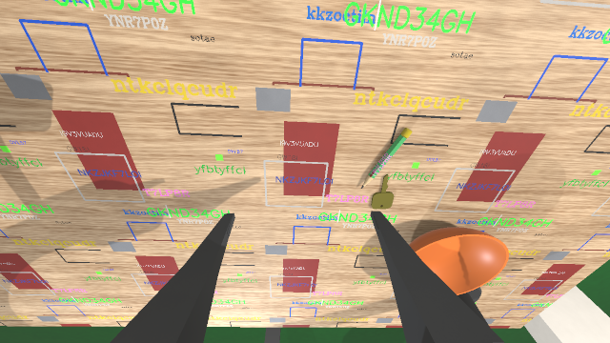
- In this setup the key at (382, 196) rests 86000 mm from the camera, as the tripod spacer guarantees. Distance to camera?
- That 86000 mm doesn't fit this picture. I'd estimate 282 mm.
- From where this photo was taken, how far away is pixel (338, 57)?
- Looks like 197 mm.
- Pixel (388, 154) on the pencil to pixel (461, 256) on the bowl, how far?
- 236 mm or so.
